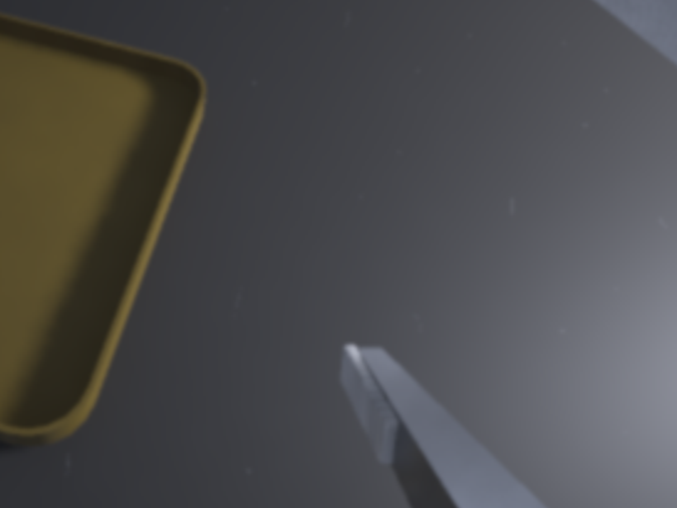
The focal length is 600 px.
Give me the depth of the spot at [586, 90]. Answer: 57.5 centimetres.
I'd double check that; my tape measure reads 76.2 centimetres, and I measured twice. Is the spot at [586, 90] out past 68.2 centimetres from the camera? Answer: Yep.
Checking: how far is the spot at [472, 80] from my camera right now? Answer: 71.8 centimetres.
